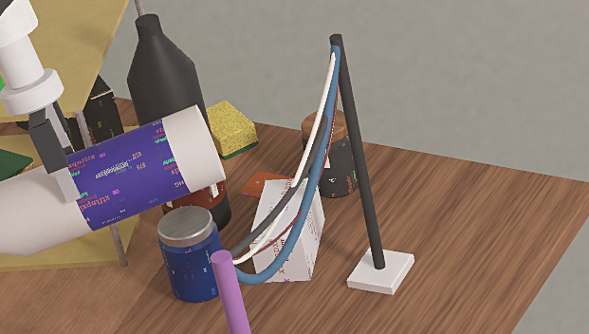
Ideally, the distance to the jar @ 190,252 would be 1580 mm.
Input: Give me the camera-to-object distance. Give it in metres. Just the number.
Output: 2.09
